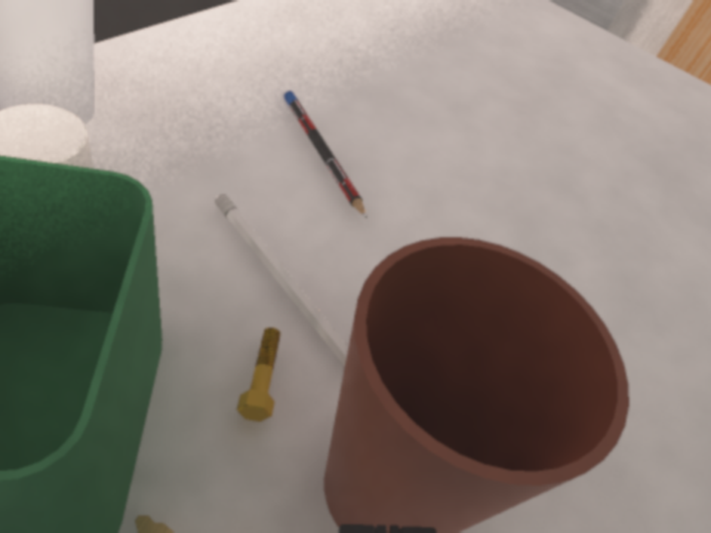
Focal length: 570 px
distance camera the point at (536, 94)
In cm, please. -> 45.3 cm
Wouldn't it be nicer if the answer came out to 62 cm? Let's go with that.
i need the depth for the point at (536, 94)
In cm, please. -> 45.3 cm
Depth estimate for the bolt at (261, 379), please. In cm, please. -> 23.1 cm
